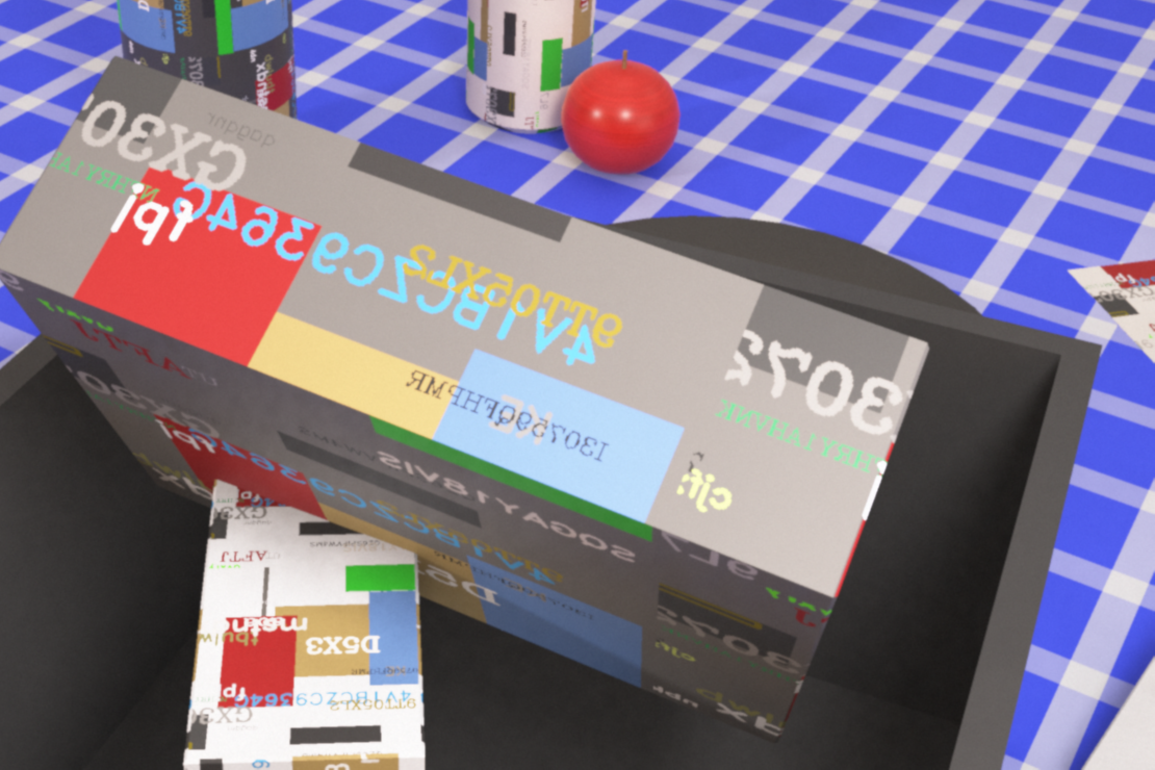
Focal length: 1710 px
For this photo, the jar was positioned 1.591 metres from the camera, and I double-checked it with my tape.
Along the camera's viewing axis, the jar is 1.591 metres out.
